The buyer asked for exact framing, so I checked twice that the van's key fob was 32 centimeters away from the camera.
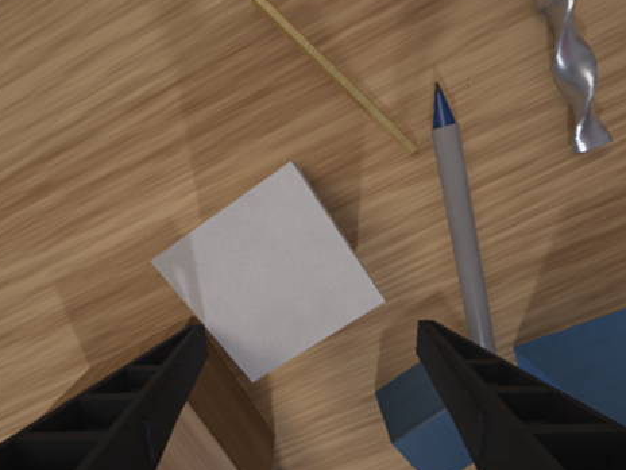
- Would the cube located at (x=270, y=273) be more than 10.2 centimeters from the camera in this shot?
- Nope
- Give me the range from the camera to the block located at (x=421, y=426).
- 12.4 centimeters
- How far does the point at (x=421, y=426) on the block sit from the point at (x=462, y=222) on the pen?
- 8.1 centimeters
